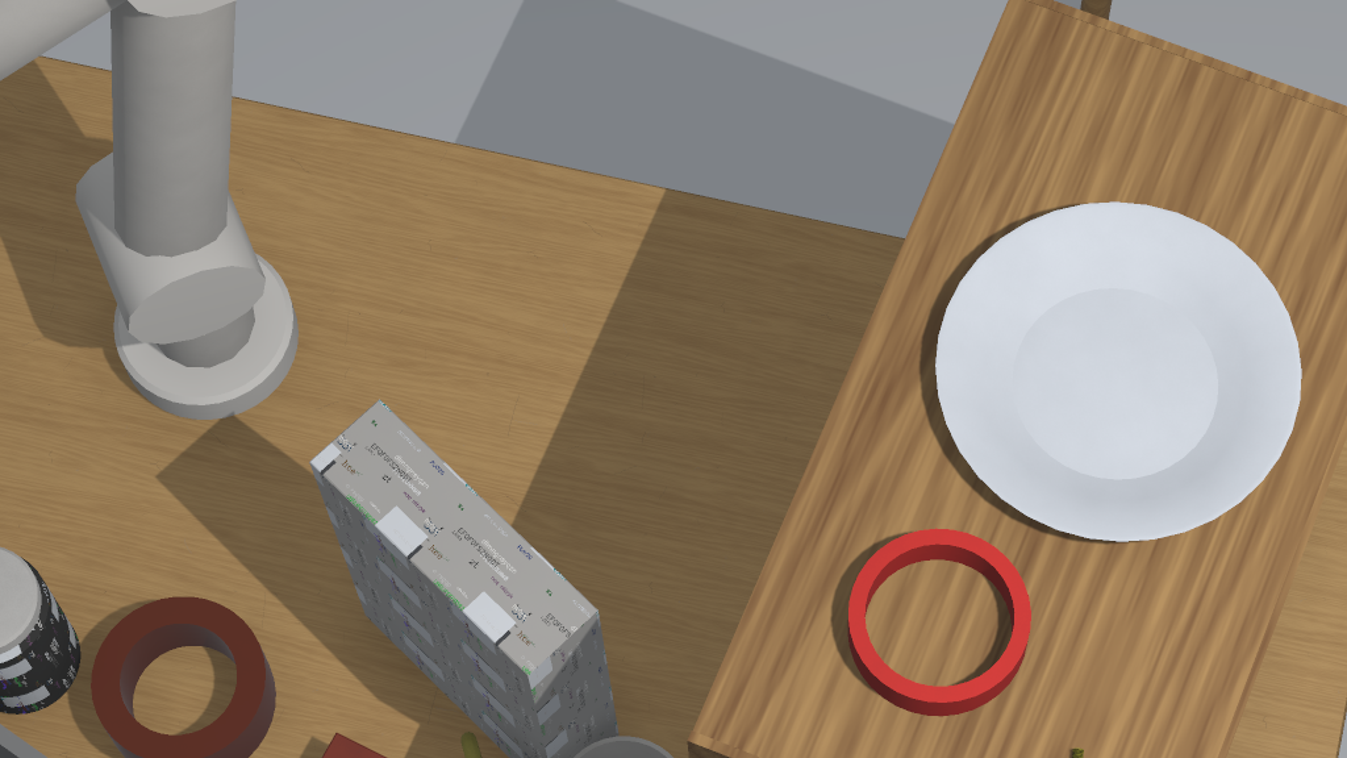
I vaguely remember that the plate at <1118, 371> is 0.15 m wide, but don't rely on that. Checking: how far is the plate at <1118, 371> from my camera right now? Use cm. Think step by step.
True size ≈ 19.0 cm
Edge pixels: (936, 353), (1300, 389)
Size in pixels = √((1300 − 936)² + (389 − 353)²) = 366 px
Focal length ≈ 3500 px
Depth = focal length × true size / size in pixels = 3500 × 19.0 / 366 = 181.7 cm
